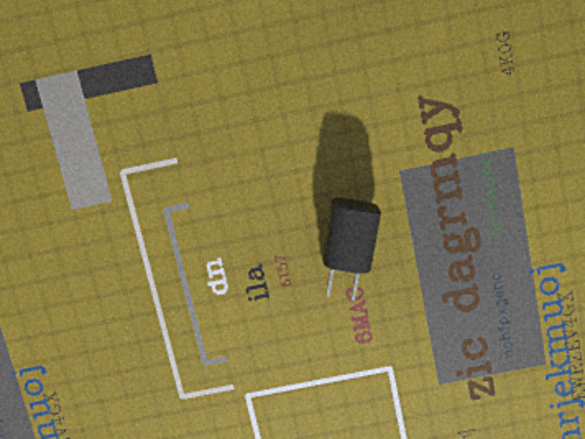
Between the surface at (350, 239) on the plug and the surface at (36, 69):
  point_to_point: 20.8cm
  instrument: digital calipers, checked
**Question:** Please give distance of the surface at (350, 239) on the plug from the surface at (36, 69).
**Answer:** 20.8cm

